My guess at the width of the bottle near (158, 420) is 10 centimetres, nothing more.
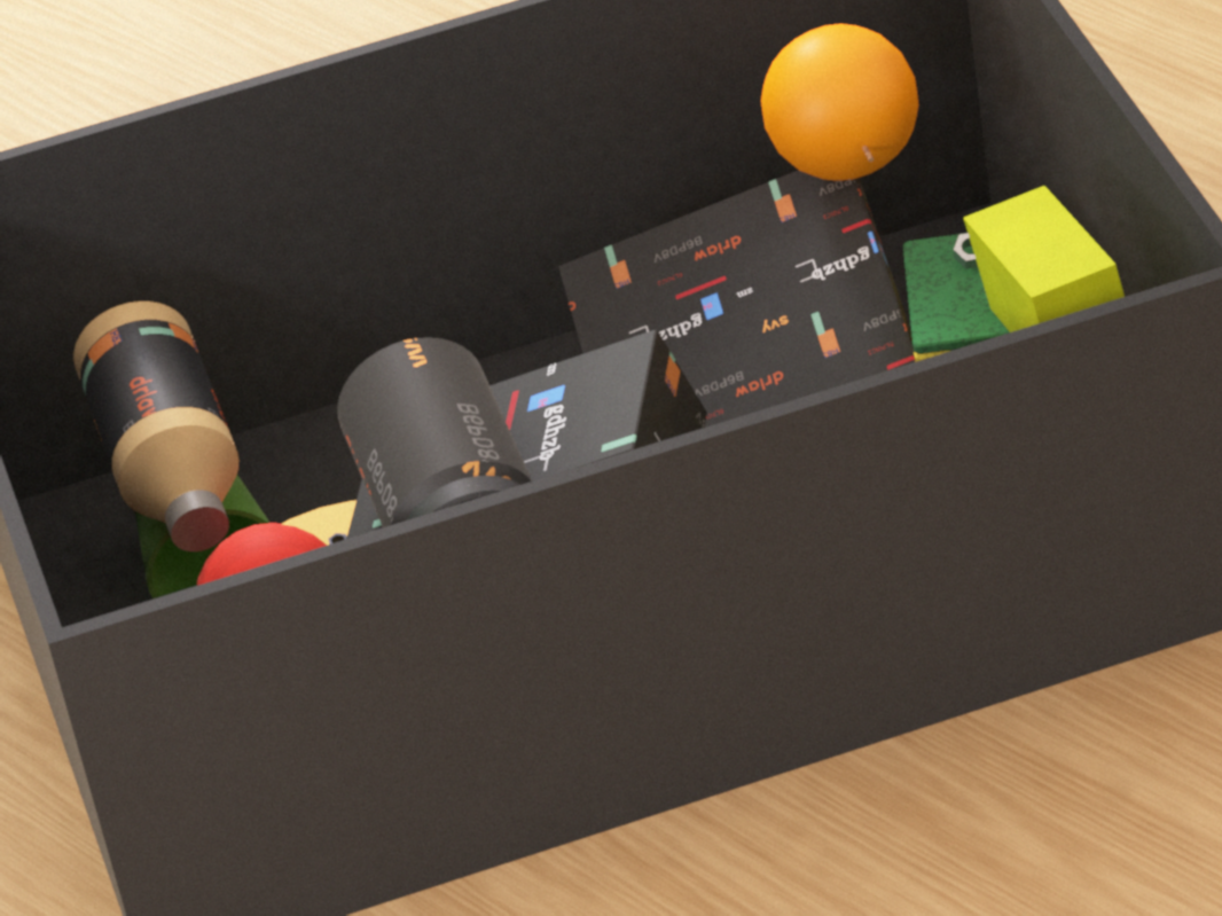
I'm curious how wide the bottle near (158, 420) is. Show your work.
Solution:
Depth ≈ 250.3 cm
Edge pixels: (105, 448), (219, 406)
Span in pixels = √((219 - 105)² + (448 - 406)²) = 121 px
Focal length ≈ 4880 px
Physical span = depth × span in pixels / focal length = 250.3 × 121 / 4880 = 6.2 cm
